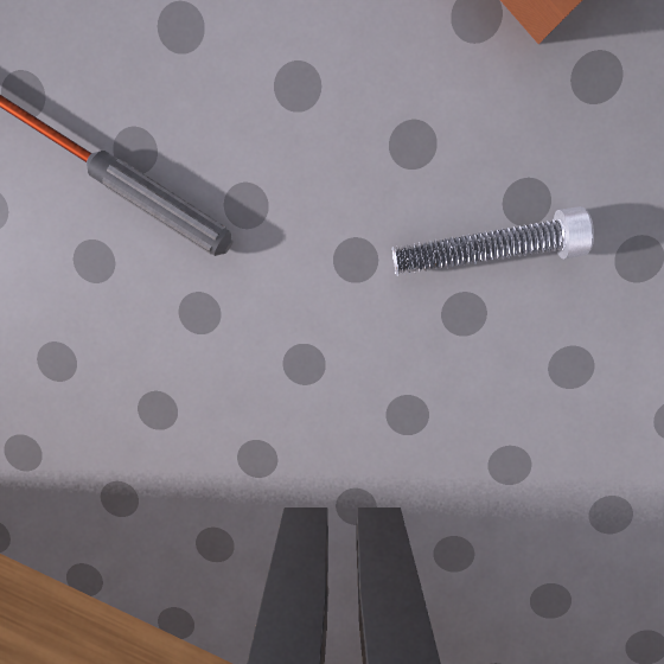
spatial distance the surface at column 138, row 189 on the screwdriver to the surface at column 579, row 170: 7in
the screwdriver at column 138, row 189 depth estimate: 8in
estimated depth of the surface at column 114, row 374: 10in
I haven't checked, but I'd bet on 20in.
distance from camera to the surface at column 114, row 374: 10in
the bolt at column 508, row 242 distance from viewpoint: 8in
